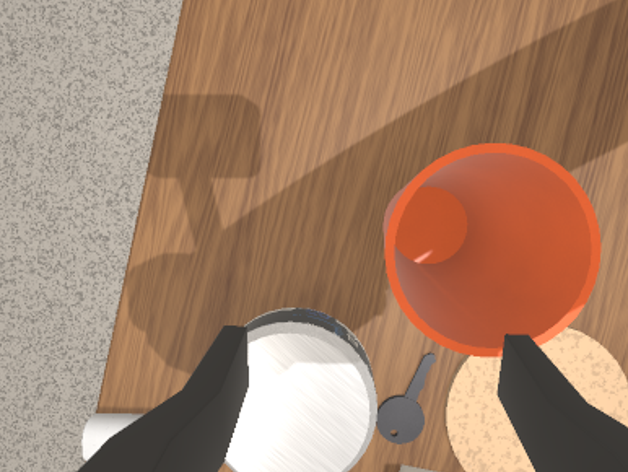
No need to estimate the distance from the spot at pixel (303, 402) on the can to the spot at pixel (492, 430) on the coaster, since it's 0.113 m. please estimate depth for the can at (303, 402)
0.225 m
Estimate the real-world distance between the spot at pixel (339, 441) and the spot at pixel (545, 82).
0.217 m
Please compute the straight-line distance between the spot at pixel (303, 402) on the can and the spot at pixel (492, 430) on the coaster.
0.113 m
